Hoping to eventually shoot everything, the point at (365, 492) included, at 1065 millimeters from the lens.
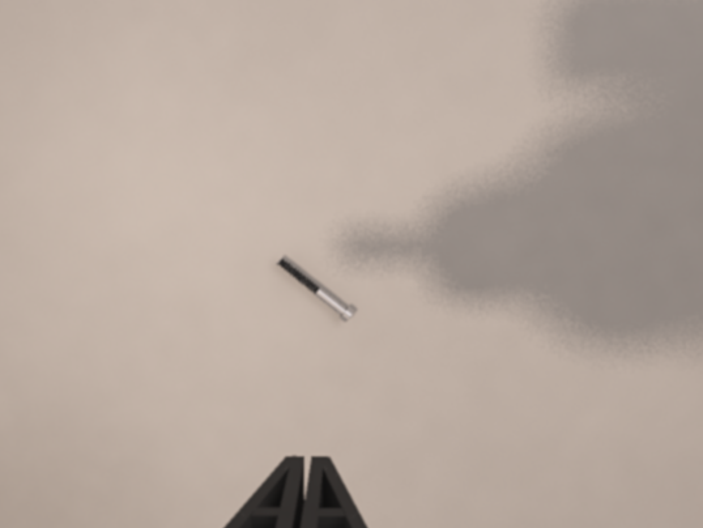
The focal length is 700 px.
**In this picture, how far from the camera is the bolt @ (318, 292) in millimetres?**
Roughly 208 millimeters.

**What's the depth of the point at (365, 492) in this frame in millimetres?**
It's 223 millimeters away.

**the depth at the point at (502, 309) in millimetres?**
The point at (502, 309) sits about 213 millimeters away.

